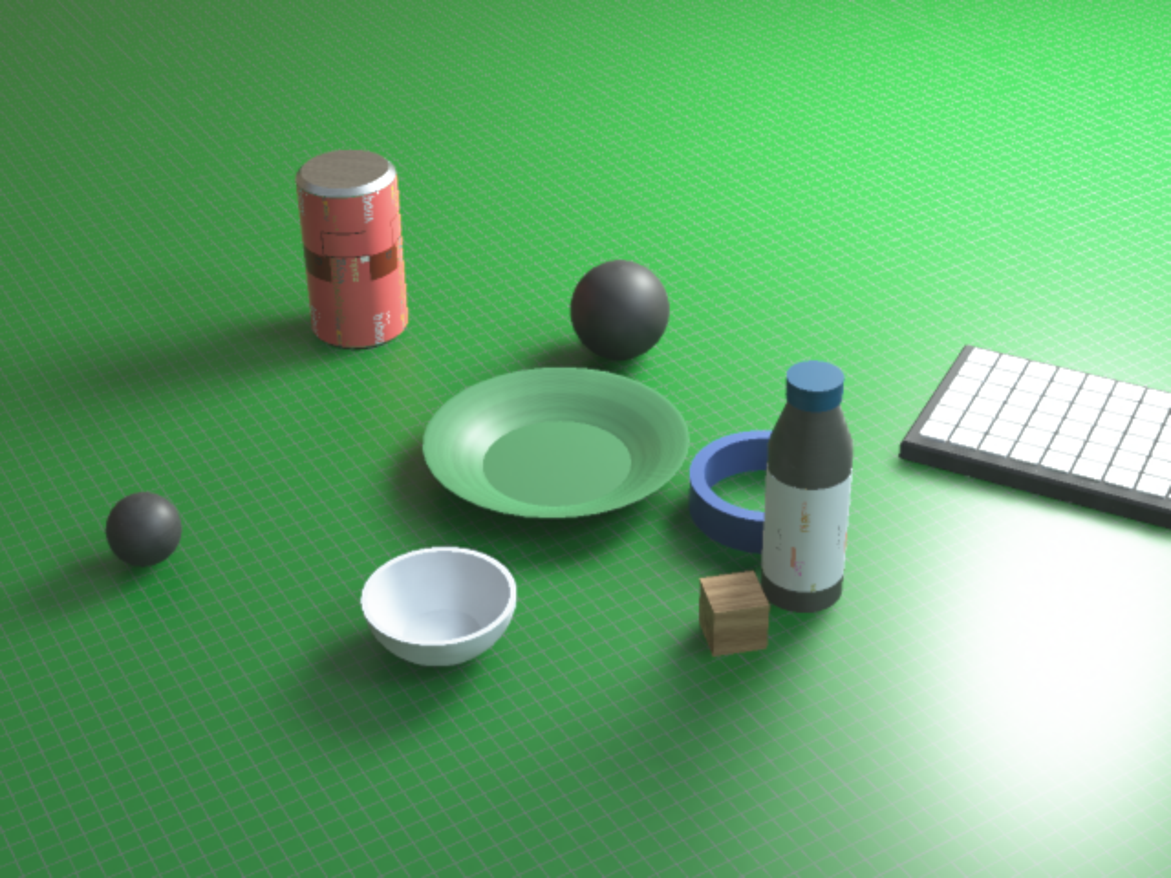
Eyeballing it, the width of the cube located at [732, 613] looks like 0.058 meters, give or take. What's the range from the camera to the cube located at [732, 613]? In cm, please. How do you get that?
Real size ≈ 3.9 cm
Opposite edges: (699, 618), (768, 608)
Size in the image = √((768 - 699)² + (618 - 608)²) = 70 px
Focal length ≈ 1870 px
Depth = focal length · real size / size in the image = 1870 · 3.9 / 70 = 104.2 cm
